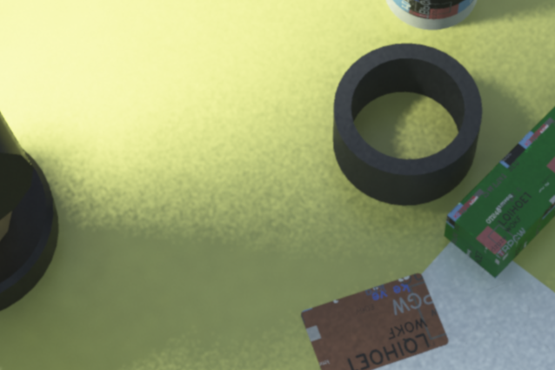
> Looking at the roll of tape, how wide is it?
roughly 0.098 meters
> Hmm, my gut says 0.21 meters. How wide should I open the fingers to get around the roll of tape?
roughly 0.098 meters
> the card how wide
roughly 0.053 meters
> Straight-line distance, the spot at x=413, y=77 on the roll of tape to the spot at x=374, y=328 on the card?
roughly 0.18 meters
